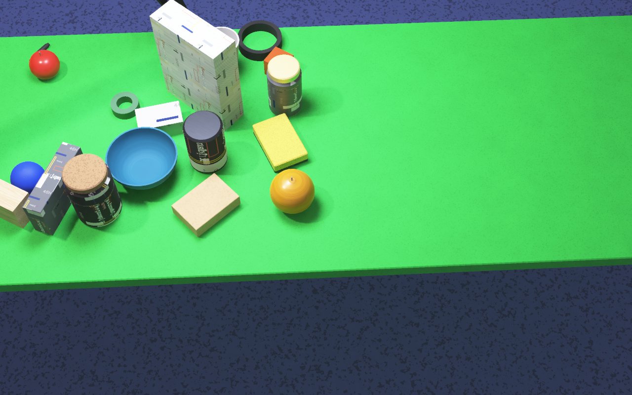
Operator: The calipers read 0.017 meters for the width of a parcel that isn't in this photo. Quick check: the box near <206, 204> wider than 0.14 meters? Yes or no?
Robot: no
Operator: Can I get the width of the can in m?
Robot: approximately 0.07 meters
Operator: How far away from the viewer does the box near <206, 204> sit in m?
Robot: approximately 1.53 meters
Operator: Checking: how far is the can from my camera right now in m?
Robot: approximately 1.5 meters
